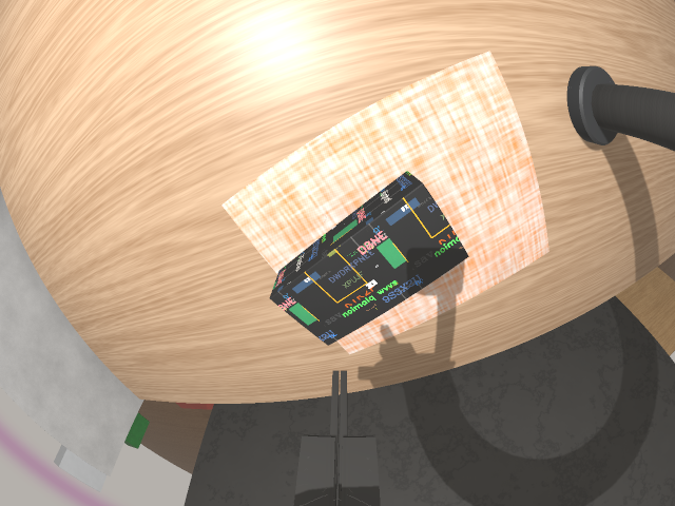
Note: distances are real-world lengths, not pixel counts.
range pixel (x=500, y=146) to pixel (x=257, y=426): 82.5 centimetres
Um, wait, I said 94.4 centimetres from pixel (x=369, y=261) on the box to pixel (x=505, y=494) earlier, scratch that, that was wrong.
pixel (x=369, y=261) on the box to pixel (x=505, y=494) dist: 56.8 centimetres
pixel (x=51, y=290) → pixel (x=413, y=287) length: 63.3 centimetres
